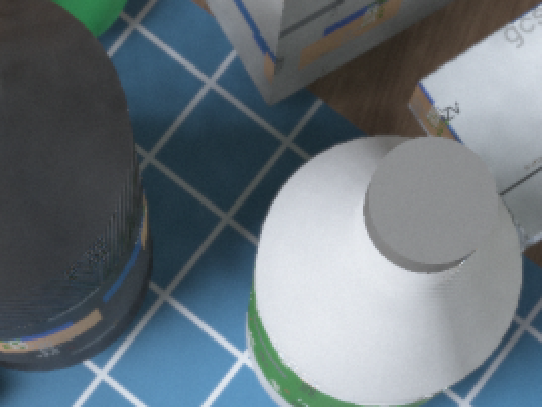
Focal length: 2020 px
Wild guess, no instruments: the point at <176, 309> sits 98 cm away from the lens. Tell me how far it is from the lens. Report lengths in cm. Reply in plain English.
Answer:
Roughly 77 cm.
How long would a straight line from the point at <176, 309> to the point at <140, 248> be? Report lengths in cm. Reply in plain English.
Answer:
Roughly 11 cm in a straight line.
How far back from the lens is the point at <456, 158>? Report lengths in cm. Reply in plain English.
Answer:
Looks like 47 cm.
